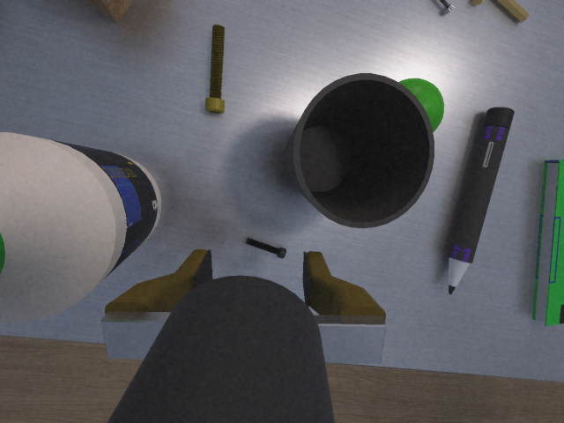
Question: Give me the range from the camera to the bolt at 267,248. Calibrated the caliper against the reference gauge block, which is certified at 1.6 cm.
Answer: 22 cm.

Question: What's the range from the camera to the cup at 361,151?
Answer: 21.3 cm.

